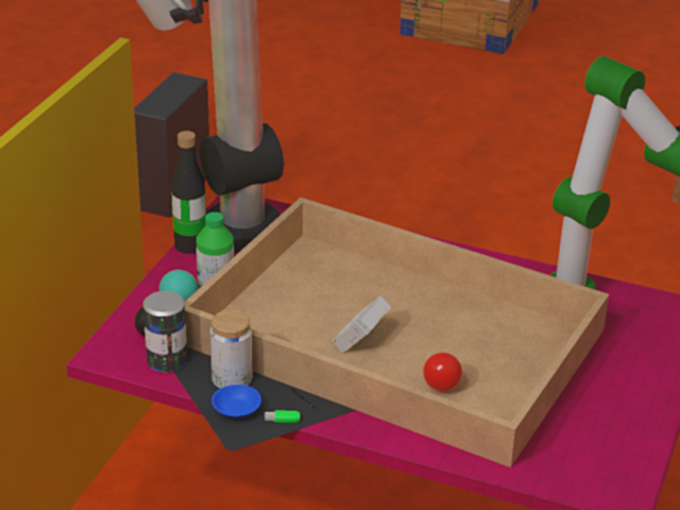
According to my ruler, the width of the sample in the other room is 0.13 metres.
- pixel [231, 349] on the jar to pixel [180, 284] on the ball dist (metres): 0.24
